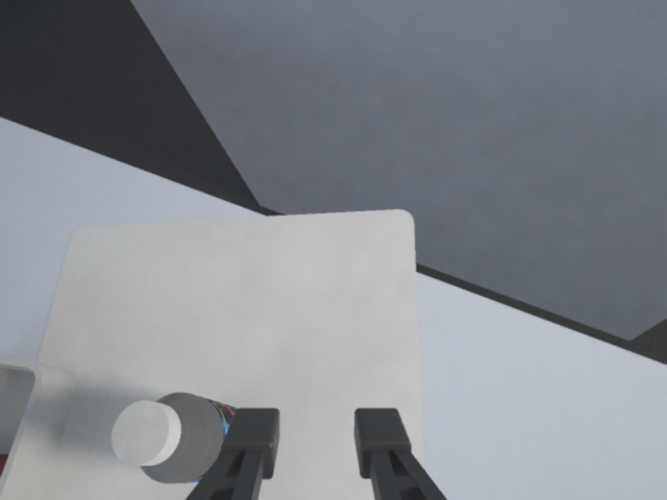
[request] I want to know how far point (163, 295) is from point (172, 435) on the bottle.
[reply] 7.2 inches.
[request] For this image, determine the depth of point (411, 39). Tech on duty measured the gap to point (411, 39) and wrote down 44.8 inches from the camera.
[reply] 44.8 inches.
